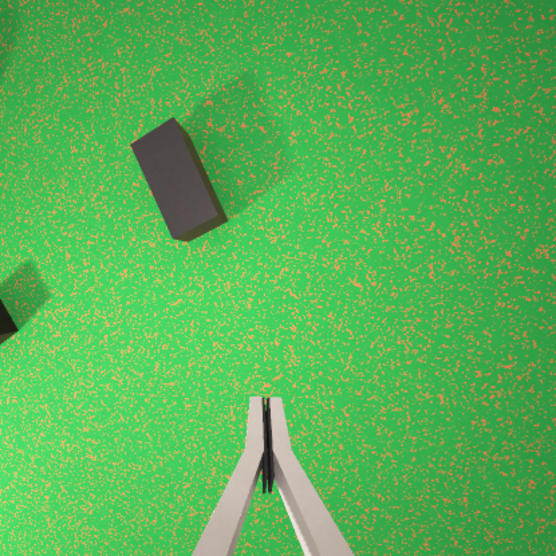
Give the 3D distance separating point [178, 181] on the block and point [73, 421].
Just about 24.1 cm.
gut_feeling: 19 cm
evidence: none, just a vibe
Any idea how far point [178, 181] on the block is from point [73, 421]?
~24.1 cm
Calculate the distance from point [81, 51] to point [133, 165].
Somewhere around 10.6 cm.
